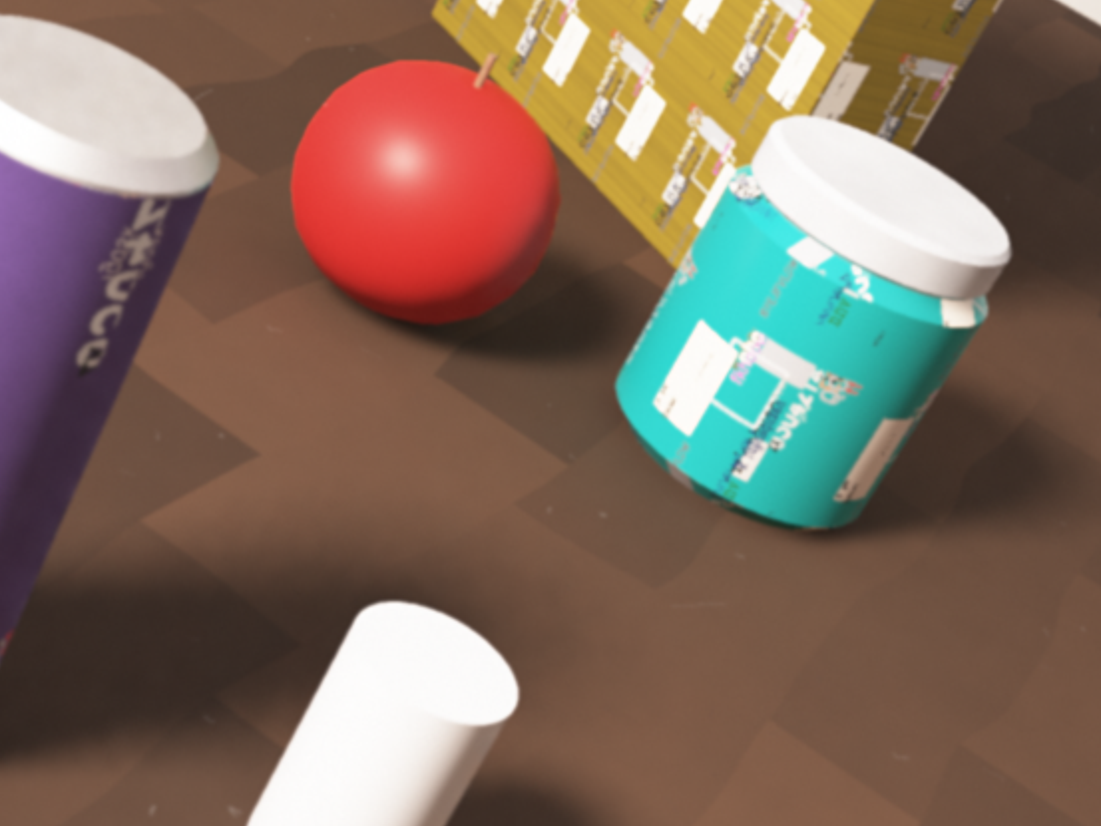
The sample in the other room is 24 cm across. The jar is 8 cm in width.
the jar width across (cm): 8
